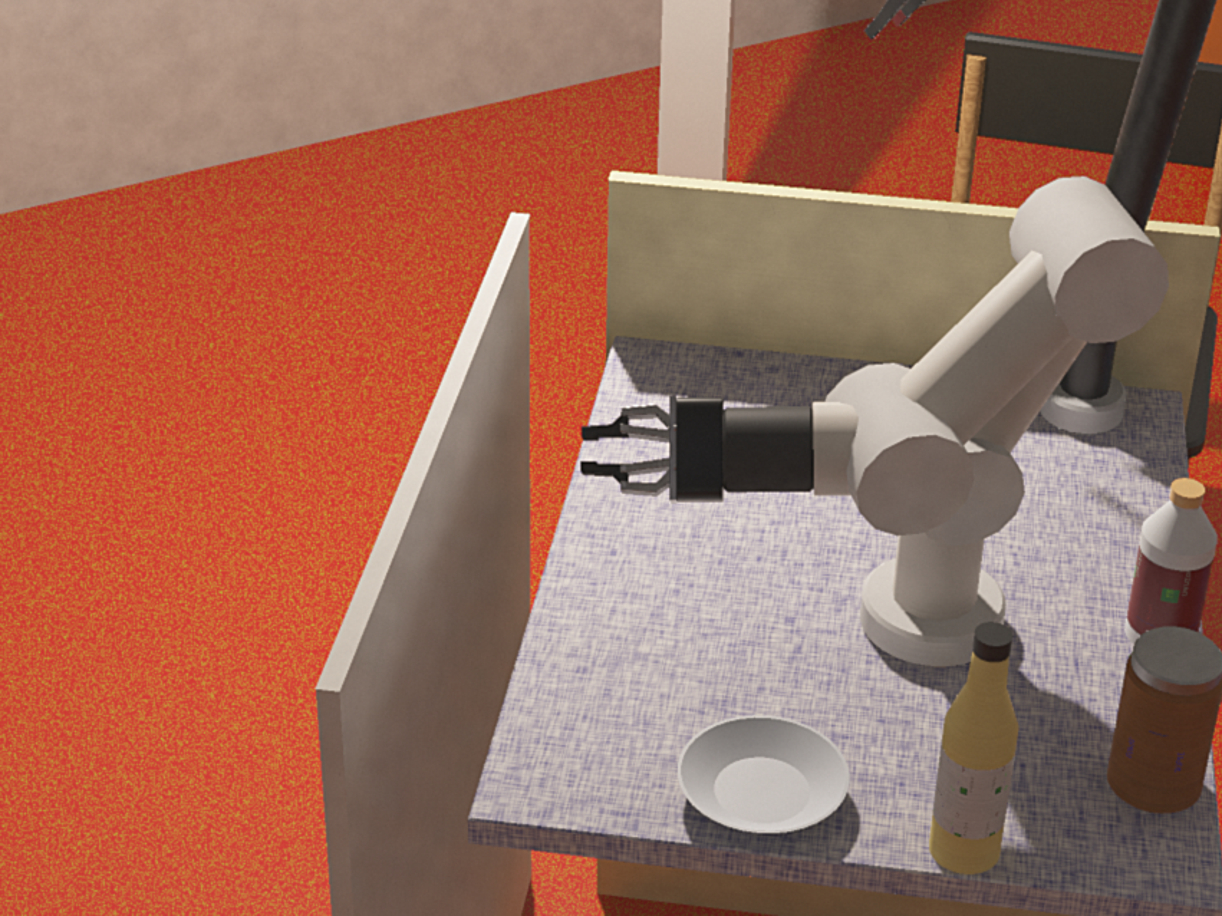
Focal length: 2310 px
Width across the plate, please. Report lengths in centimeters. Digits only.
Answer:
15
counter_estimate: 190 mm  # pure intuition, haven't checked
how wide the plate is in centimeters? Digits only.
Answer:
15
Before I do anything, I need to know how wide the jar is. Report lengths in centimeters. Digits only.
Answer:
8
